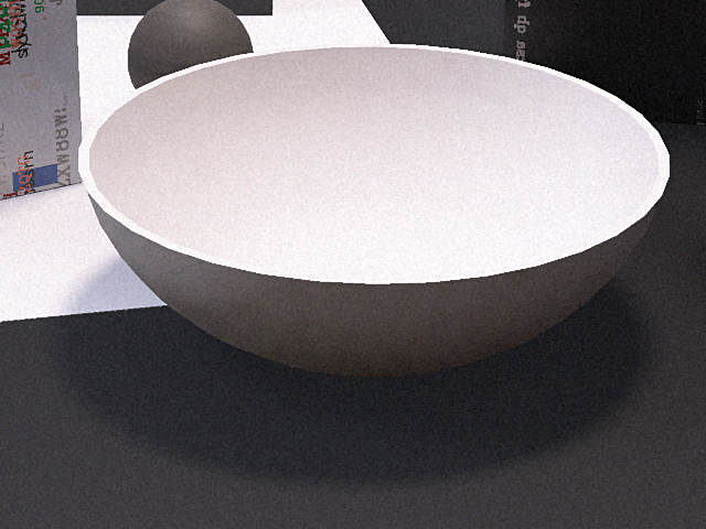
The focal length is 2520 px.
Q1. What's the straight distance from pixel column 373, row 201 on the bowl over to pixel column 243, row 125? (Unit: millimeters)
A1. 46 mm.

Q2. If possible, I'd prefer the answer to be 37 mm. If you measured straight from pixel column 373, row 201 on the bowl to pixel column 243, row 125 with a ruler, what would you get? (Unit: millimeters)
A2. 46 mm.

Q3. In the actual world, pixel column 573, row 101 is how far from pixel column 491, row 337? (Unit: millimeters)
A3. 119 mm.

